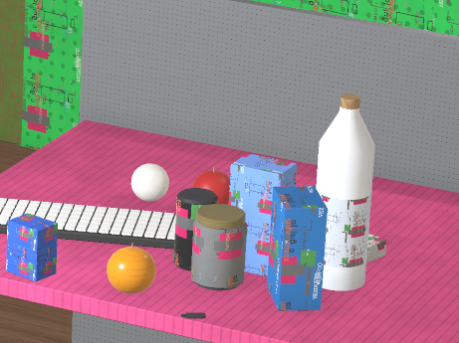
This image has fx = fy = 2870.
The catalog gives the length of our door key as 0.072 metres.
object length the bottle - 0.32 metres
